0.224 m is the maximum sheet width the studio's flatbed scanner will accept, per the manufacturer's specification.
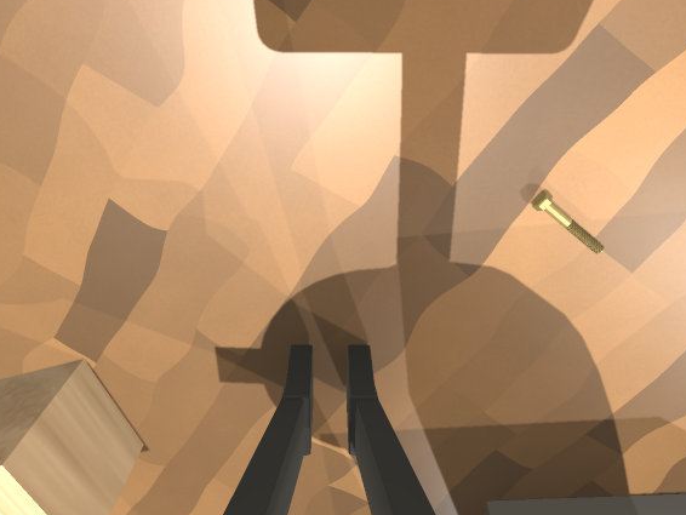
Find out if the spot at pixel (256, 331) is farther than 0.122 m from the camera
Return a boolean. true
